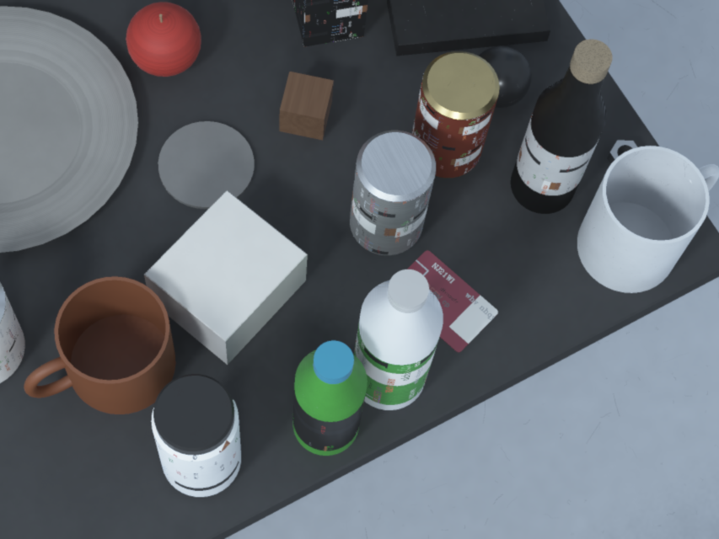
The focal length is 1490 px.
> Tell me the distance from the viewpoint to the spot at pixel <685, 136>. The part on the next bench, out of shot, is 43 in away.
Measured from the camera, the spot at pixel <685, 136> is 82.8 in away.
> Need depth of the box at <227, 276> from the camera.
The distance from the camera to the box at <227, 276> is 49.1 in.
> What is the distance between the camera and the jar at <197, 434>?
The camera sees the jar at <197, 434> at a depth of 43.9 in.
